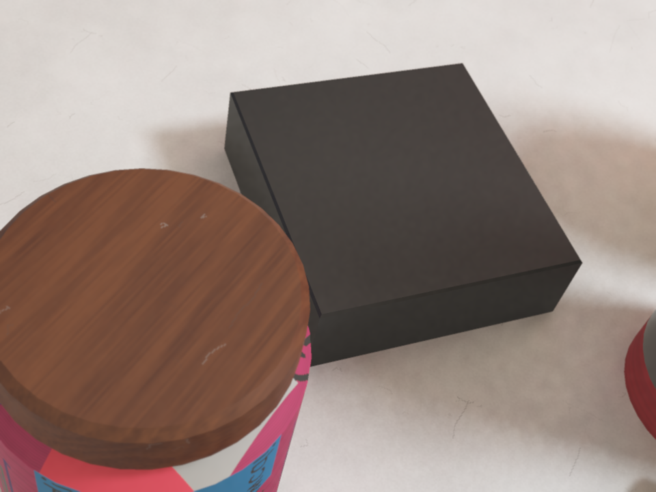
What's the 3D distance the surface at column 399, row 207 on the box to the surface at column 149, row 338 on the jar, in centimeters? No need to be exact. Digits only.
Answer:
14
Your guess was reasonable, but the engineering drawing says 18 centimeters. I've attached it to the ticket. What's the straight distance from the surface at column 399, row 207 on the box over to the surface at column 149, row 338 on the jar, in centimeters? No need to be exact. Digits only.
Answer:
18
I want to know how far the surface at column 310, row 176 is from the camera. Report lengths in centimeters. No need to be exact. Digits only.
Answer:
40
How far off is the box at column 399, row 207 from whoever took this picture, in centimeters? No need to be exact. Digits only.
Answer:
40
